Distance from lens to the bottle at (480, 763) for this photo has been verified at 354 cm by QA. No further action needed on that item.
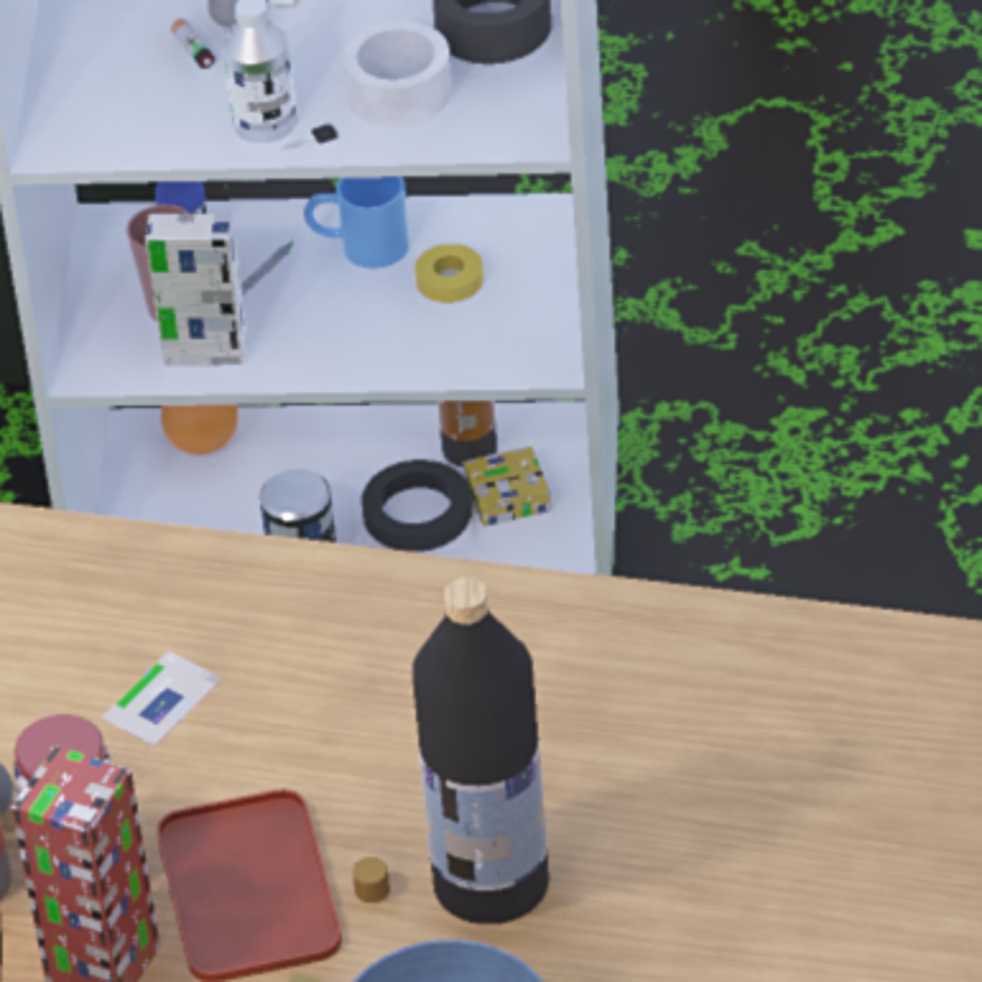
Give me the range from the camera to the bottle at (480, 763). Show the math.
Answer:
Depth = 354.0 cm (given)
There's nothing to calculate: the depth is 354.0 cm.
